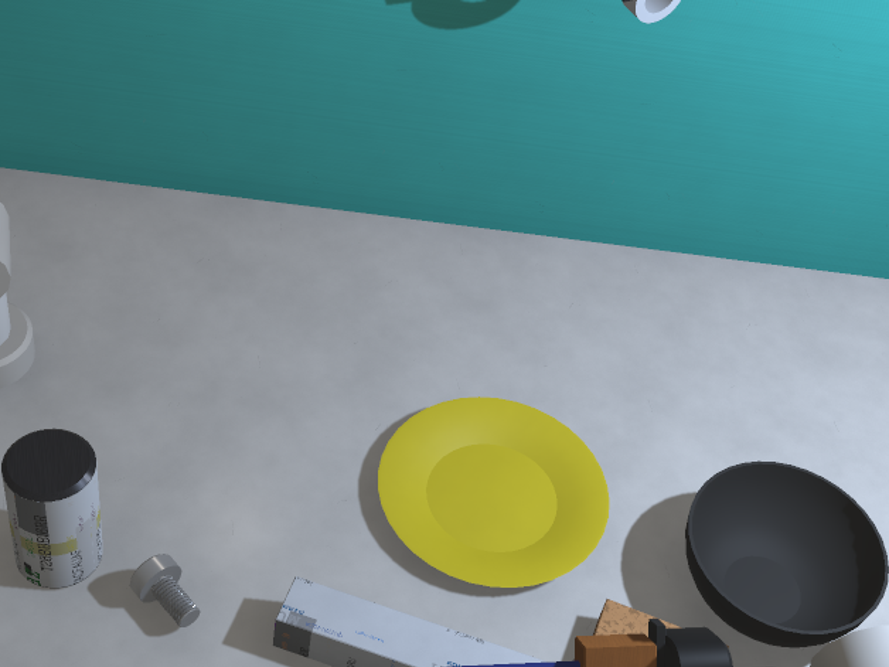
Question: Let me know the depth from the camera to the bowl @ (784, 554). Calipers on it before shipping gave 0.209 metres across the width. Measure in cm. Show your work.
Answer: Physical span: about 20.9 cm (your figure)
Opposite edges: (691, 510), (878, 603)
Apparent span = sqrt((878 - 691)^2 + (603 - 510)^2) = 209 px
Focal length: about 1360 px
Distance from the camera = focal length * physical span / apparent span = 1360 * 20.9 / 209 = 136.0 cm
